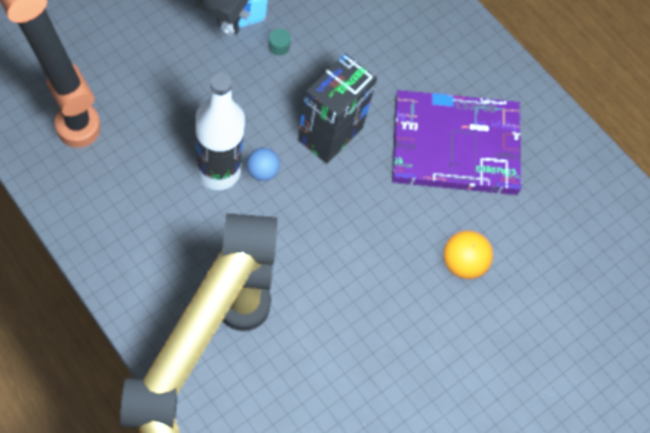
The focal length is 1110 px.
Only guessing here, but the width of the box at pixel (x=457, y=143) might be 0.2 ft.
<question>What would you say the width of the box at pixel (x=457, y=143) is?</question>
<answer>0.7 ft</answer>
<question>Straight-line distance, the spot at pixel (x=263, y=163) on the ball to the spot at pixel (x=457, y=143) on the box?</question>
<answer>1.1 ft</answer>
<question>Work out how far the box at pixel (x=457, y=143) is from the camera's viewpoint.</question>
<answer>6.2 ft</answer>
